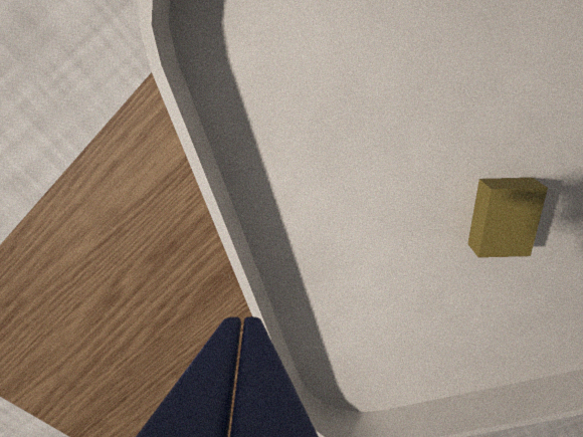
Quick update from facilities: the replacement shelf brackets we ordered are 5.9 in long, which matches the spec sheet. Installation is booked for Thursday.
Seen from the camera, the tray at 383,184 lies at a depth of 9 in.
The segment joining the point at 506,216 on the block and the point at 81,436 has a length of 12 in.
